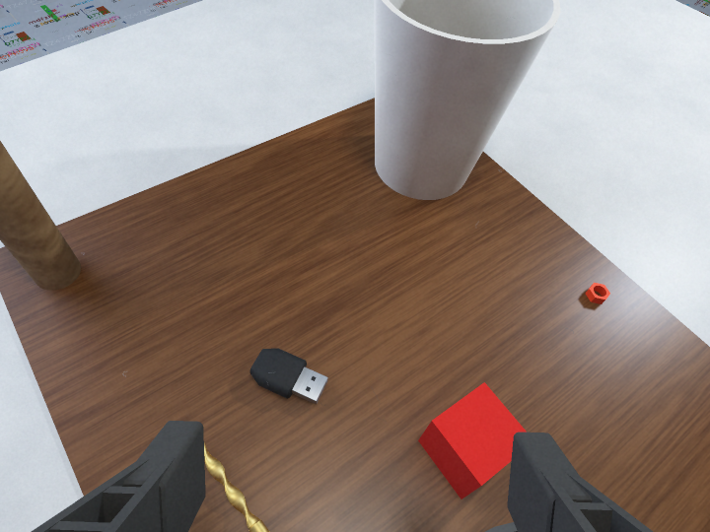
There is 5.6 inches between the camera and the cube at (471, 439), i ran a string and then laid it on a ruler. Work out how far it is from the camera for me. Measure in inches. 5.6 inches
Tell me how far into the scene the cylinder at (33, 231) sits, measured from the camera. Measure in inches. 6.2 inches
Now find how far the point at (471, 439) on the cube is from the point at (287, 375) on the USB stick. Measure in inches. 2.4 inches
